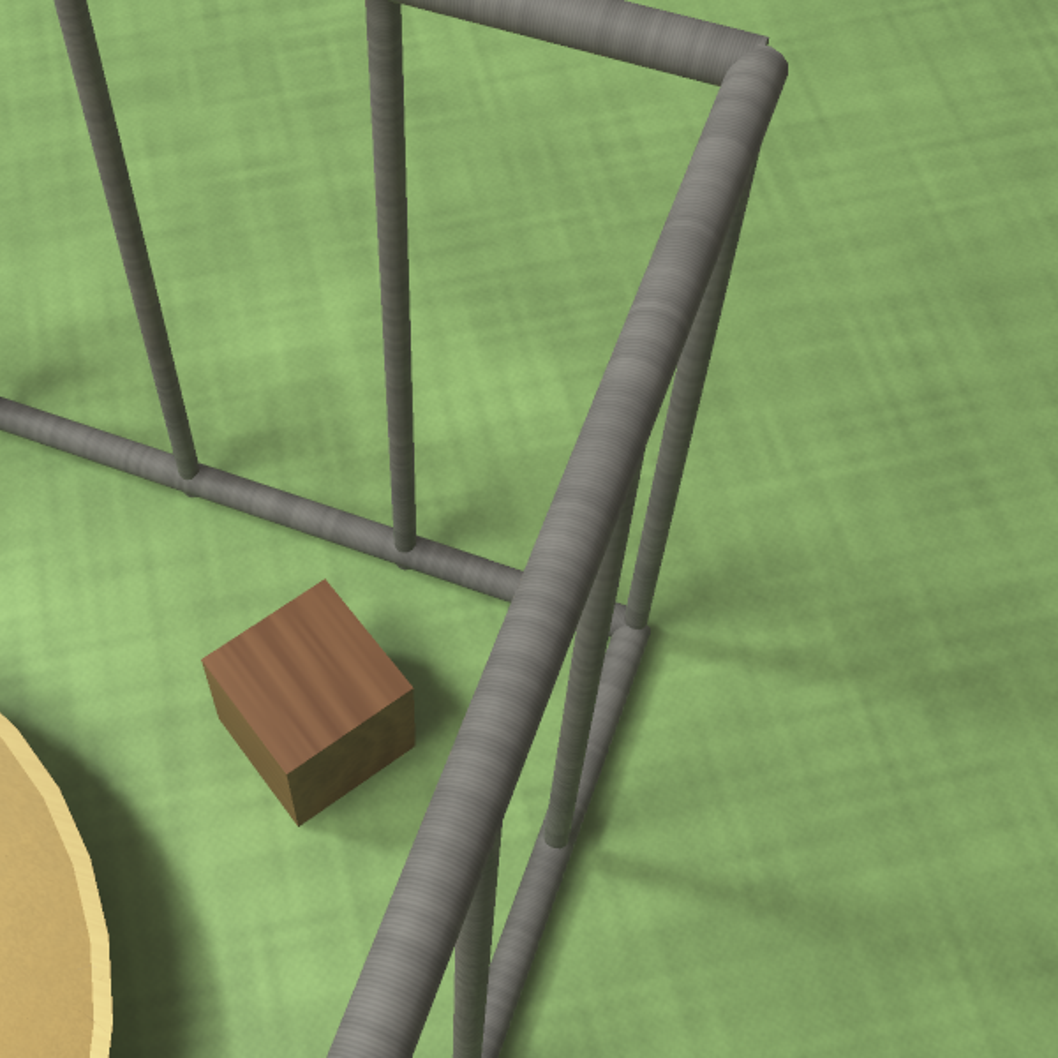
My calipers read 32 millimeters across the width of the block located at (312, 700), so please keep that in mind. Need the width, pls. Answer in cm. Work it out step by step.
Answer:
True span = 3.2 cm, as given
So the width is 3.2 cm.
